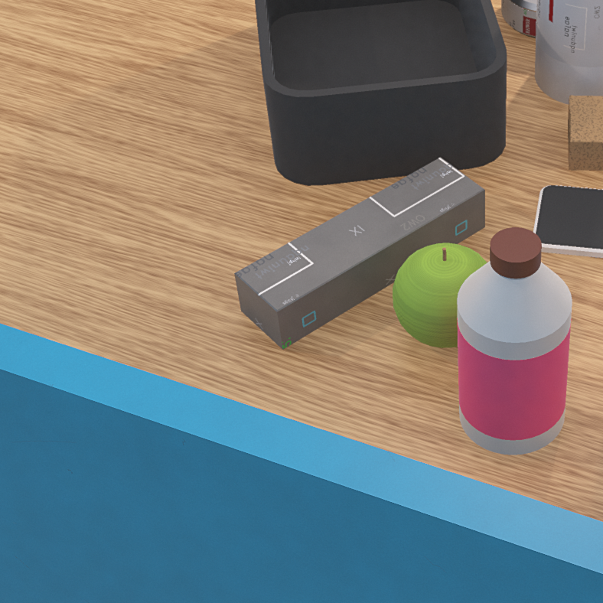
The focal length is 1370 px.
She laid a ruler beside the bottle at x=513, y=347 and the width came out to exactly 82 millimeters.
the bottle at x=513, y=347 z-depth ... 991 millimeters
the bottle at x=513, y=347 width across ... 82 millimeters
